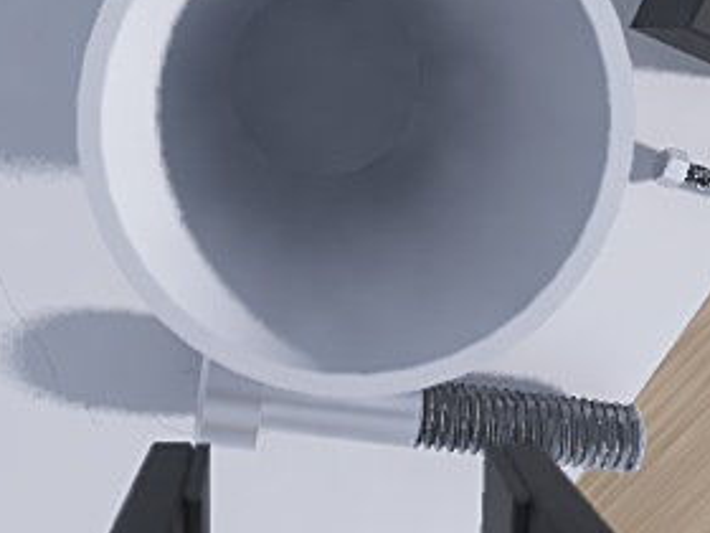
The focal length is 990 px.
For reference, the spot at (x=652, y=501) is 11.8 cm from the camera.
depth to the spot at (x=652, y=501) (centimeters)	11.8
